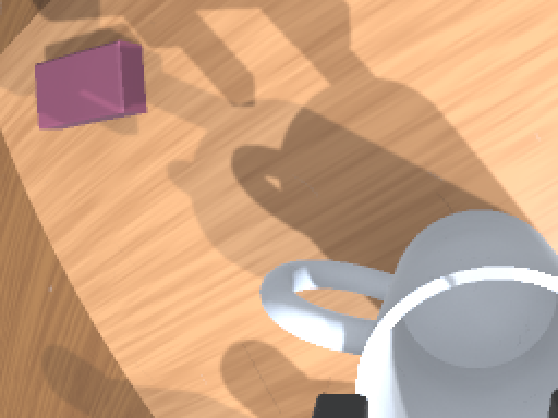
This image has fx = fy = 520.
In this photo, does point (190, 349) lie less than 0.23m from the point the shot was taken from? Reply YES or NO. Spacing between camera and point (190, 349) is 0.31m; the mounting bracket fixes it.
NO.
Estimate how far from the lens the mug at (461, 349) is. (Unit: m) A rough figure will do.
Roughly 0.25m.
